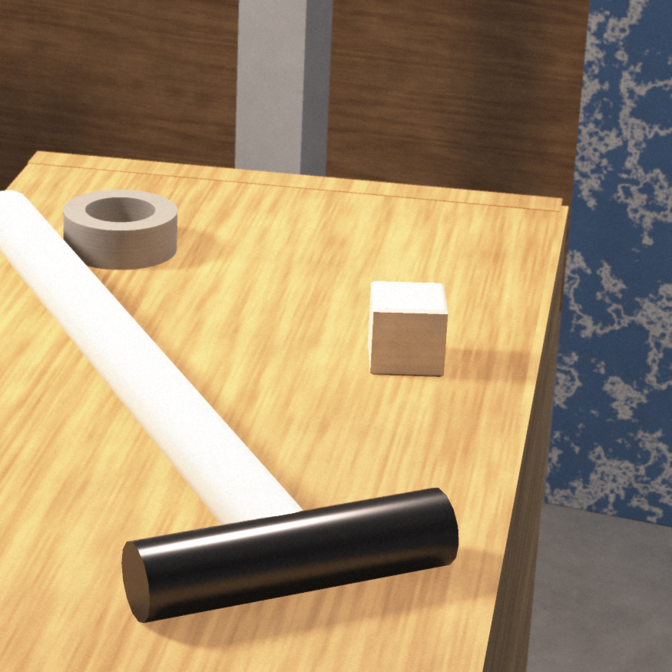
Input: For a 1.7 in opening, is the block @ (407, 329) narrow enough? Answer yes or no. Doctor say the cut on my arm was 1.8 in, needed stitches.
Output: yes
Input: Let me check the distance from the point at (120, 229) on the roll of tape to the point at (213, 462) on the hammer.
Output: about 9.2 in
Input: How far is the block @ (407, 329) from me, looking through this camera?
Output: about 34.6 in
